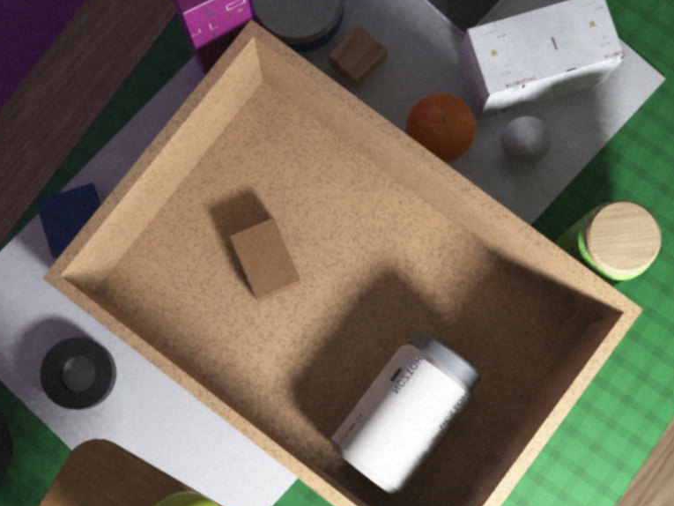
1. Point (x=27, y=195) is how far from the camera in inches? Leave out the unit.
64.9
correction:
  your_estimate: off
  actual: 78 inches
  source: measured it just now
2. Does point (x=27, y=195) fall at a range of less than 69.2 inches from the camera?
no
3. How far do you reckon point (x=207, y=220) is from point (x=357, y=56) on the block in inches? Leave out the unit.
9.2
